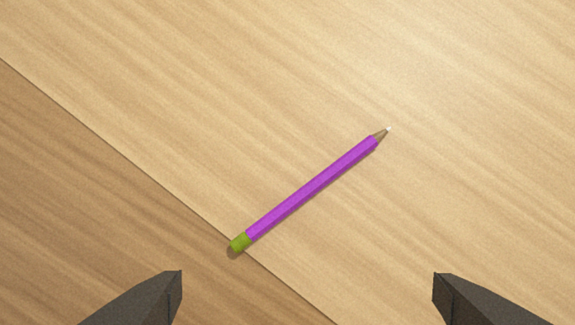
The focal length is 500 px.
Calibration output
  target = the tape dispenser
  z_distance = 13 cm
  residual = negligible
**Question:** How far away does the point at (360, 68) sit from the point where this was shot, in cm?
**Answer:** 33.9

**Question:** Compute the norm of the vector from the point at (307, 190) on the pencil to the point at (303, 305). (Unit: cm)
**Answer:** 7.2

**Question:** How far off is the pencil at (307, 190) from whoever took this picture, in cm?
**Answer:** 31.7

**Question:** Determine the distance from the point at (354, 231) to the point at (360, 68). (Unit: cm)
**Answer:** 10.9

